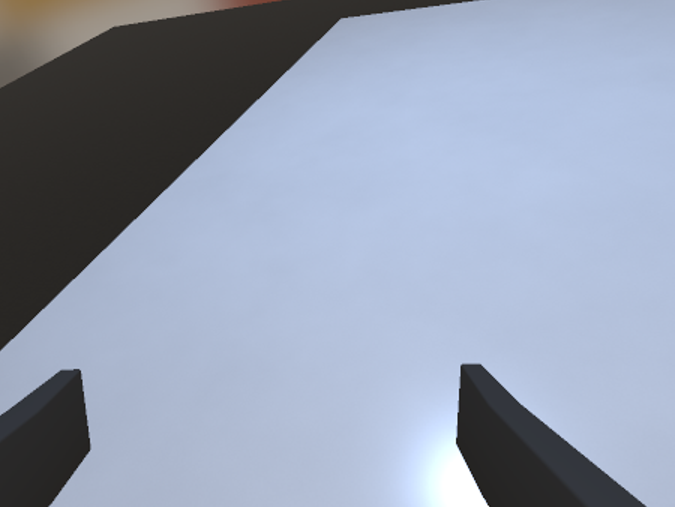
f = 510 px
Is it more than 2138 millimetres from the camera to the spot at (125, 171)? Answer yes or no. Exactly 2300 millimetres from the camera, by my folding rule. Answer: yes
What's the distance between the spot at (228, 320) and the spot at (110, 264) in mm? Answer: approximately 99 millimetres
